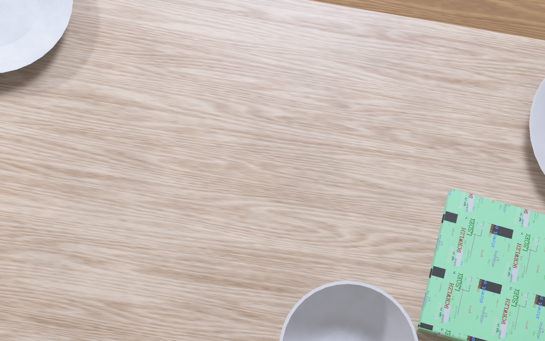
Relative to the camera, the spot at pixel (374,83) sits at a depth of 1239 mm.
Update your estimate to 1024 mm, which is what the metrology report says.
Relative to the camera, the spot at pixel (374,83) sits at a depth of 1024 mm.
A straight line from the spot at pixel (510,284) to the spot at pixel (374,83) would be 198 mm long.
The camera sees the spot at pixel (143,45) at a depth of 1014 mm.
